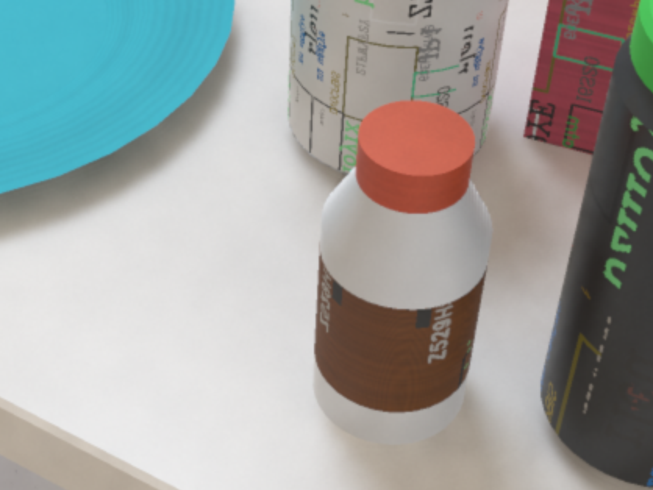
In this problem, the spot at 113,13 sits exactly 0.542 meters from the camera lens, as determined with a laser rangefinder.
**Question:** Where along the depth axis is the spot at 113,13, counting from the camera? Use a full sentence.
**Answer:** Relative to the camera, the spot at 113,13 sits at a depth of 0.542 meters.

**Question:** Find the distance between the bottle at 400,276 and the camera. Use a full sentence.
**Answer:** The bottle at 400,276 sits 0.354 meters from the camera.

